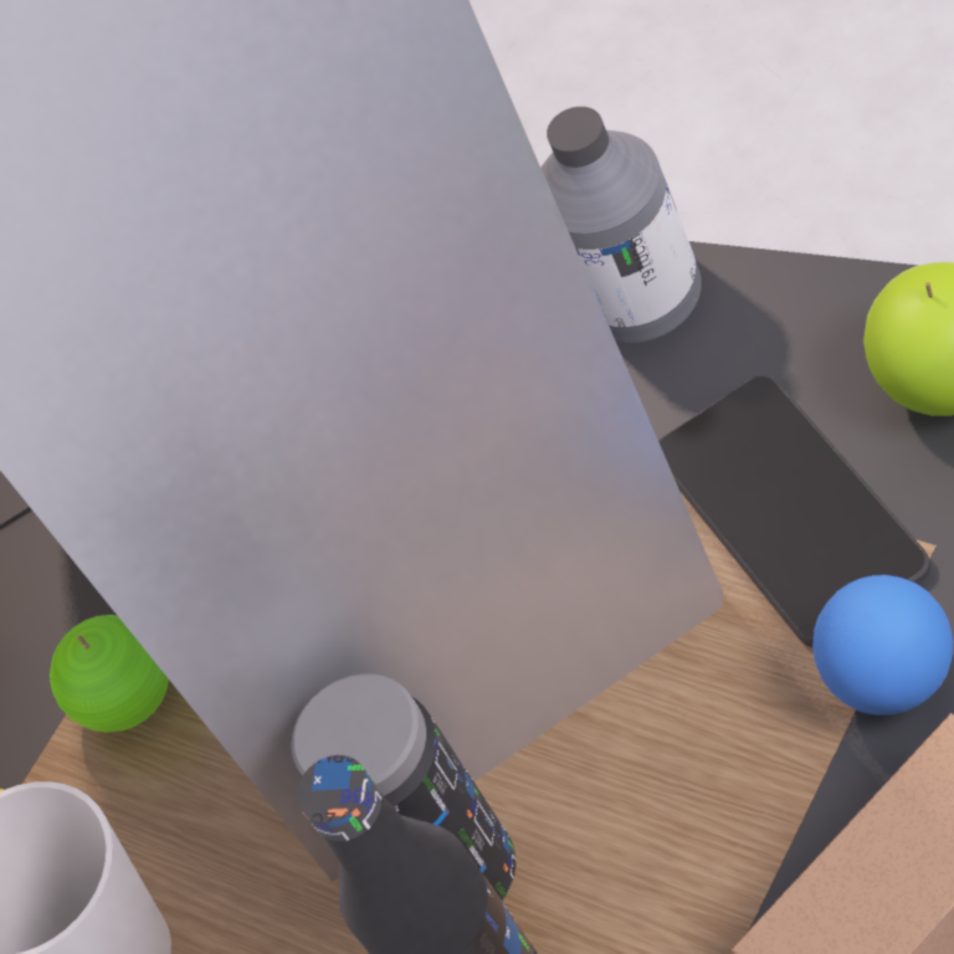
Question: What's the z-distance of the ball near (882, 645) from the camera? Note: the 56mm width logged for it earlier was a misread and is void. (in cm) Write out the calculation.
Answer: True size ≈ 6.5 cm
Edges: (833, 596), (931, 693)
Apparent size = √((931 - 833)² + (693 - 596)²) = 138 px
Focal length ≈ 2620 px
Depth = focal length × true size / apparent size = 2620 × 6.5 / 138 = 123.4 cm
